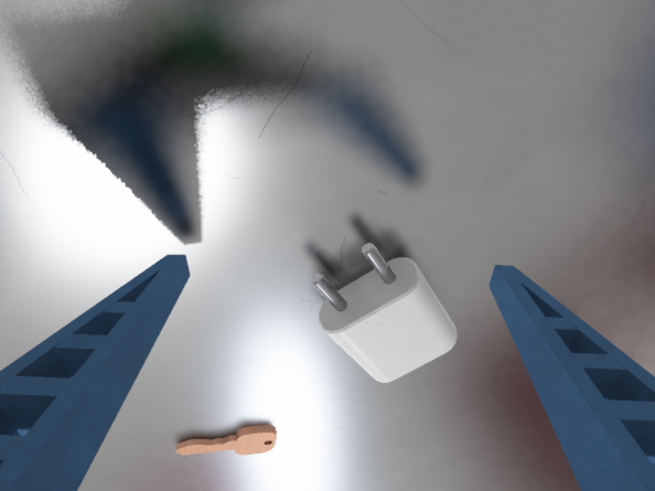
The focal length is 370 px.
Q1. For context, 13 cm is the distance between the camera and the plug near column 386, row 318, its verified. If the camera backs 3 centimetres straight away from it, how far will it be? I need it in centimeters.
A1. 16 centimetres

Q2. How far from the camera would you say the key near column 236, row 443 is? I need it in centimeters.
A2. roughly 18.8 centimetres

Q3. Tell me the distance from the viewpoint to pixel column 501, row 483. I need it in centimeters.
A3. roughly 31.7 centimetres

